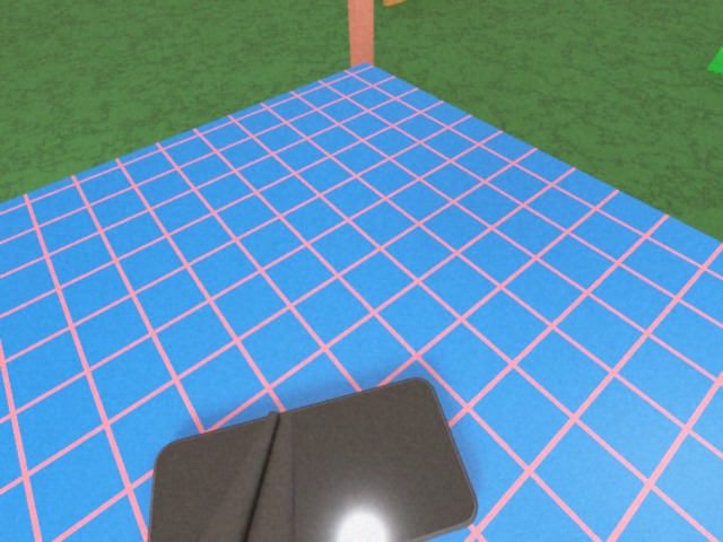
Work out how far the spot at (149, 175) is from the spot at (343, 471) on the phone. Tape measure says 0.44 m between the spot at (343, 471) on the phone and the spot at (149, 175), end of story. 0.44 m
